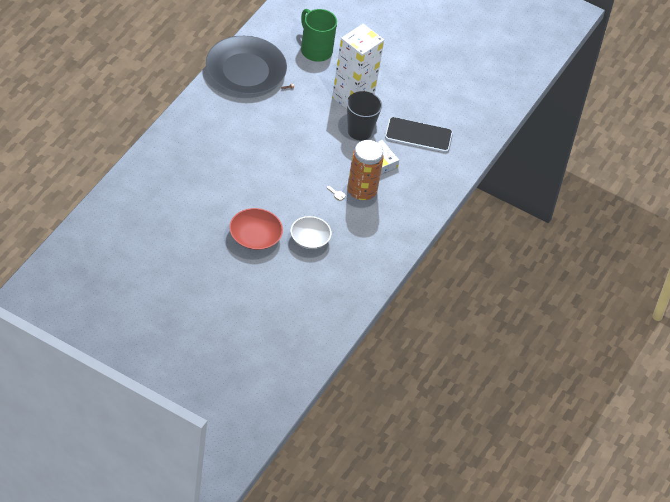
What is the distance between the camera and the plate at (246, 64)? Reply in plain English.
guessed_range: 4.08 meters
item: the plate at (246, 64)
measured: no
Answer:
Approximately 5.04 meters.
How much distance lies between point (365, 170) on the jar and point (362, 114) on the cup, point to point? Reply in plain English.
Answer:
~0.26 meters
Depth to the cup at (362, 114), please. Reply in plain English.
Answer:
The camera is 4.94 meters from the cup at (362, 114).
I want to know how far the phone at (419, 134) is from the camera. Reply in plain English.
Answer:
It's 4.94 meters away.
